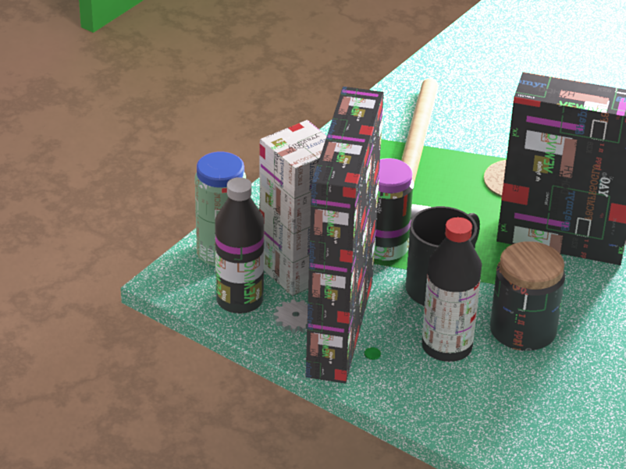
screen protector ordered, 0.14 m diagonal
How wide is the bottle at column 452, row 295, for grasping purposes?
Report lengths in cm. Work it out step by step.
Depth ≈ 207.3 cm
Edge pixels: (426, 287), (479, 292)
Size in the image = √((479 − 426)² + (292 − 287)²) = 53 px
Focal length ≈ 1740 px
Physical size = depth × size in the image / focal length = 207.3 × 53 / 1740 = 6.3 cm
